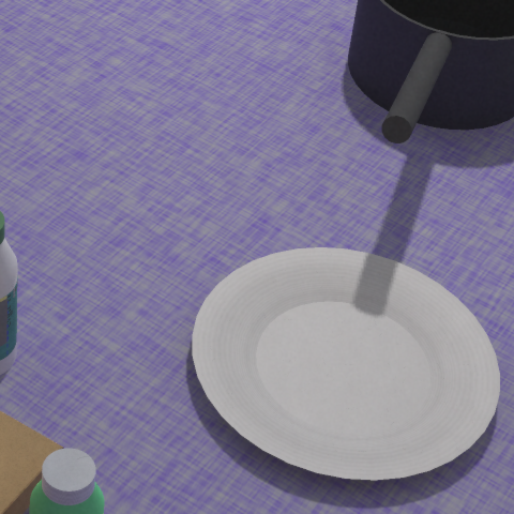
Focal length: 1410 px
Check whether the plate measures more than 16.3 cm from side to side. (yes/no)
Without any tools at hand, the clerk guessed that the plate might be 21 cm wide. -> Yes.
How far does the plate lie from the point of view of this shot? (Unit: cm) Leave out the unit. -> 99.1
